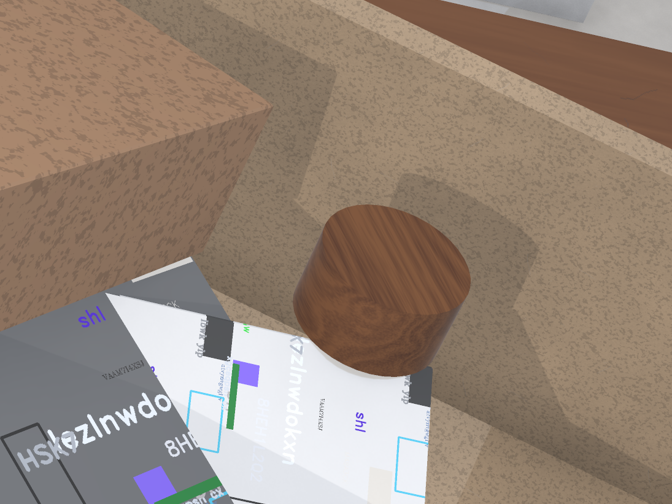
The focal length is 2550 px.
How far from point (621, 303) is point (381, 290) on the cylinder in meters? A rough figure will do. around 0.12 meters
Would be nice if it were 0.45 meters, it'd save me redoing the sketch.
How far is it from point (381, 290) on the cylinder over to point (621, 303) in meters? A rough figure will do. around 0.12 meters
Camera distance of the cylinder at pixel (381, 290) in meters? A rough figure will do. around 0.84 meters
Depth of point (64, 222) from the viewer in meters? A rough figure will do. around 0.75 meters
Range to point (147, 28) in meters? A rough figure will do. around 0.85 meters
